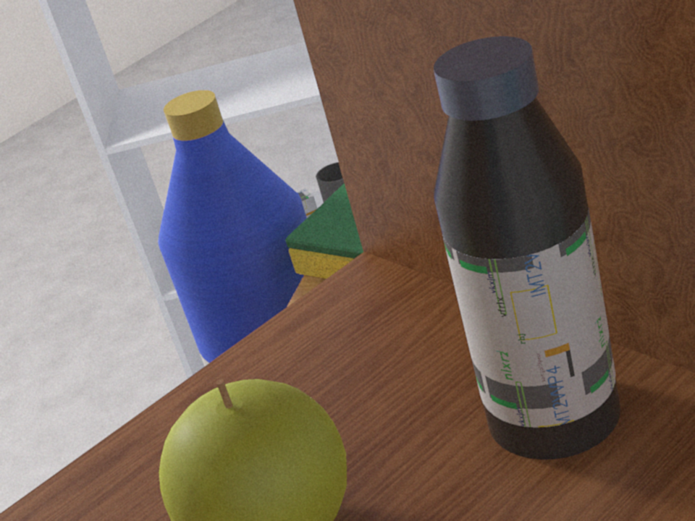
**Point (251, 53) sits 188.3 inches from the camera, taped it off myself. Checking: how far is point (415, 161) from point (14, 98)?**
167.7 inches.

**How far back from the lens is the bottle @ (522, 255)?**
18.7 inches.

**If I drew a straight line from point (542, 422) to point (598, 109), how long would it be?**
5.3 inches.

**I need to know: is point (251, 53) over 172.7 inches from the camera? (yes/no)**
Yes.

